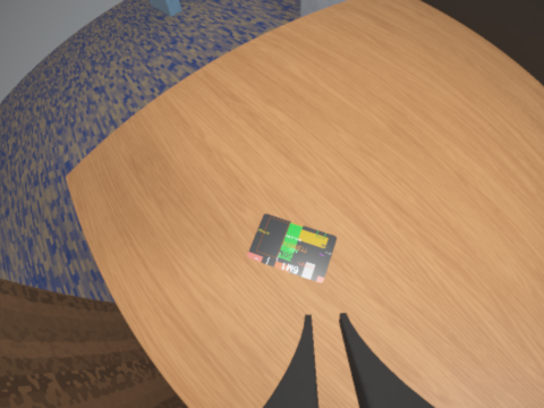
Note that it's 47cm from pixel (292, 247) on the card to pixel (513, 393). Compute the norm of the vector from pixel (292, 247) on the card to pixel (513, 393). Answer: 47cm
